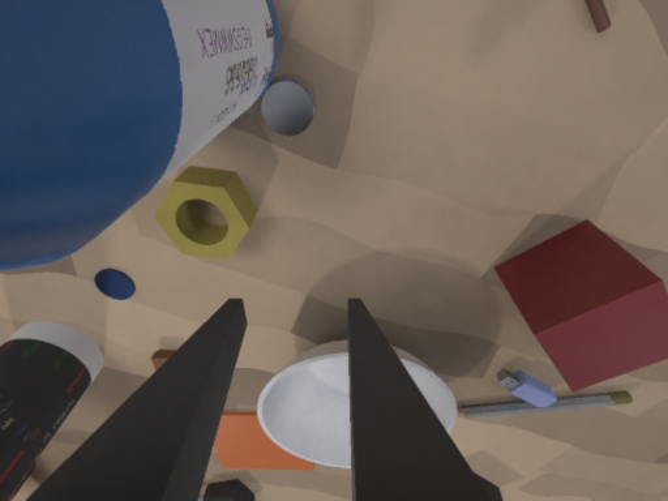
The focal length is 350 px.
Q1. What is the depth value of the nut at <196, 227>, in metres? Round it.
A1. 0.18

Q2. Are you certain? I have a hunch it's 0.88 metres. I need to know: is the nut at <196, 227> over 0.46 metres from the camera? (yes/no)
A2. no

